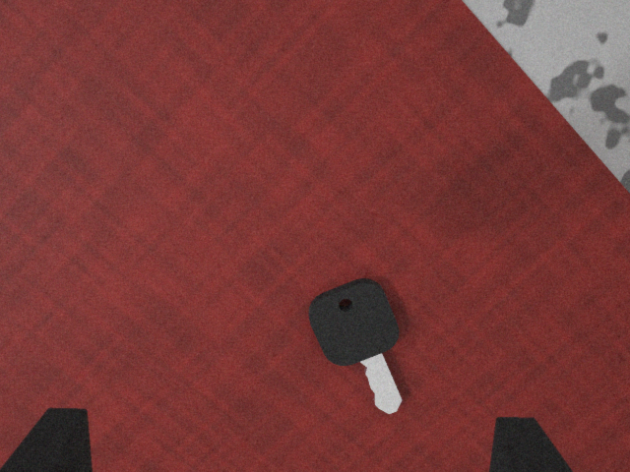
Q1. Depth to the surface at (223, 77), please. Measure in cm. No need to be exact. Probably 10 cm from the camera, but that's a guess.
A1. 17 cm

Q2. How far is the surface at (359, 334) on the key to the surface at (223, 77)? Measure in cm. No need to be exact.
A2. 8 cm

